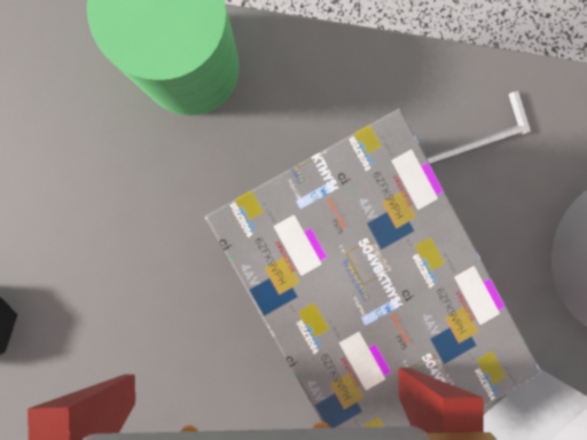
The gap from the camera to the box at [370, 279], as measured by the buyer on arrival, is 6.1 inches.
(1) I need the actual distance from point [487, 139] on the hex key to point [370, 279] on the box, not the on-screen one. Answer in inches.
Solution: ~5.1 inches.
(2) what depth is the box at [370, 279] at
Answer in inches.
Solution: 6.1 inches.
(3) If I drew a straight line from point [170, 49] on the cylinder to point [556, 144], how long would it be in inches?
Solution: ~8.6 inches.
